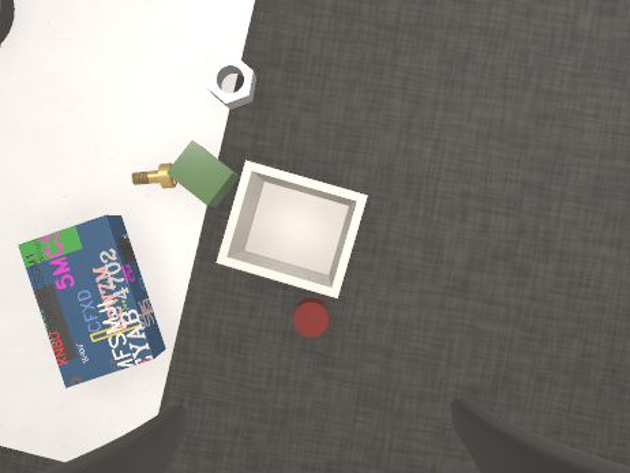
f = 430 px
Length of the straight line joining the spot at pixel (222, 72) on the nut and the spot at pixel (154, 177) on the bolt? I get 115 mm.
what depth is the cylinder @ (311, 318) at 386 mm from the camera.
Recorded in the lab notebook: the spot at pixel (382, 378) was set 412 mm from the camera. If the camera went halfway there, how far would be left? That comes to 206 mm.
